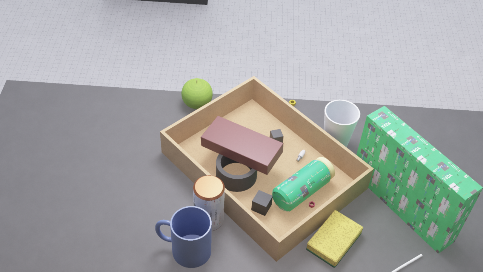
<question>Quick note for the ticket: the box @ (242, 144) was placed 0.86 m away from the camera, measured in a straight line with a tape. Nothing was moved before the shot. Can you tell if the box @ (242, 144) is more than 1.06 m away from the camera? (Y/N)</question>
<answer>N.</answer>
